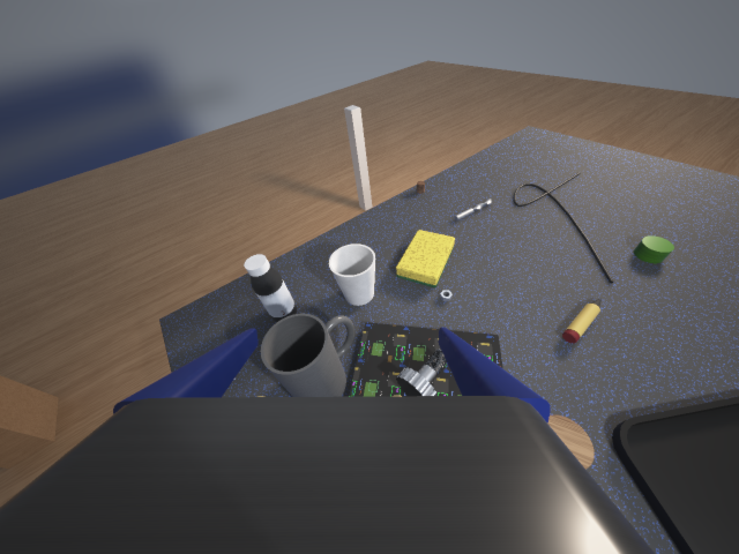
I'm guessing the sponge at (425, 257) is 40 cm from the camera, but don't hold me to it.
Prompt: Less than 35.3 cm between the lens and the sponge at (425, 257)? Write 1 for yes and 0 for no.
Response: 0

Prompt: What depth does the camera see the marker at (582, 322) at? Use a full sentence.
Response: Seen from the camera, the marker at (582, 322) lies at a depth of 37.2 cm.

